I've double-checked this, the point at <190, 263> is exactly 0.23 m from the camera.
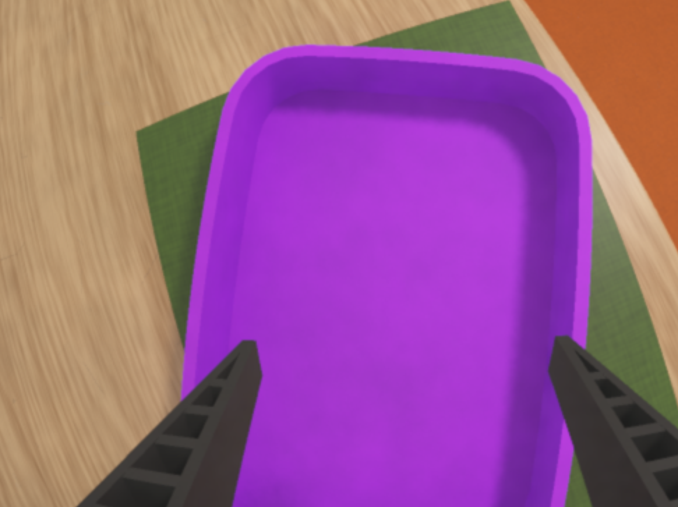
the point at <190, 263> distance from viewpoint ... 0.23 m
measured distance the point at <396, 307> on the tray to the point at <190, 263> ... 0.1 m
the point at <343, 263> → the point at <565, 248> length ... 0.095 m
